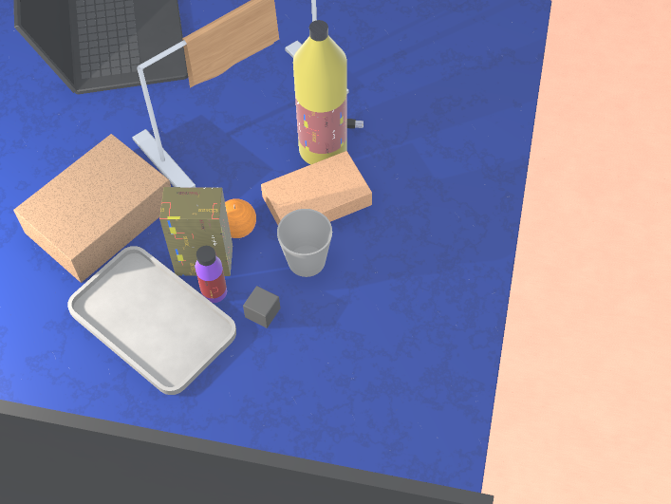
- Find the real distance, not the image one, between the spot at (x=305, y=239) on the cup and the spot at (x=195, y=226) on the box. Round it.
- It comes to 0.2 meters.
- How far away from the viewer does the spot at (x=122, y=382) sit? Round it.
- Its depth is about 1.7 meters.
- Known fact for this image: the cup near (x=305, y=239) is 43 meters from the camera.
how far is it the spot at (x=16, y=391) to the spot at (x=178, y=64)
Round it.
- ~0.7 meters
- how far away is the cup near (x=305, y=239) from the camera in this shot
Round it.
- It looks closer to 1.8 meters, so I'd double-check that 43 meters.
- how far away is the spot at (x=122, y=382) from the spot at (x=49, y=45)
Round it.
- Somewhere around 0.7 meters.
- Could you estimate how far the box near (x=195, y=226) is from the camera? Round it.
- 1.6 meters or so.
